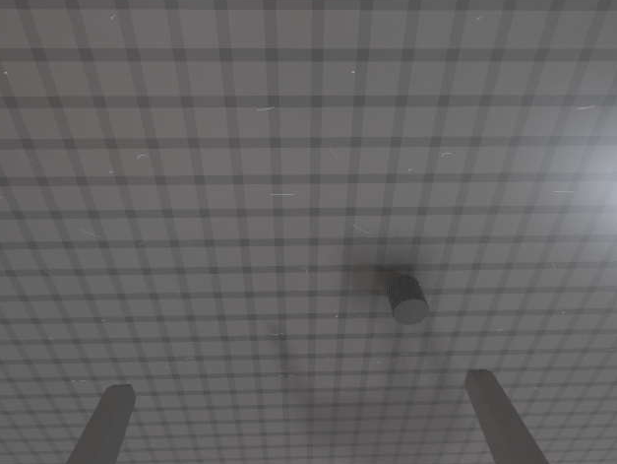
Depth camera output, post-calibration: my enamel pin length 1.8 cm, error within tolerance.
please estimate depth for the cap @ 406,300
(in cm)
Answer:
26.2 cm
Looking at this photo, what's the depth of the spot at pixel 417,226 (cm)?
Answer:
25.8 cm
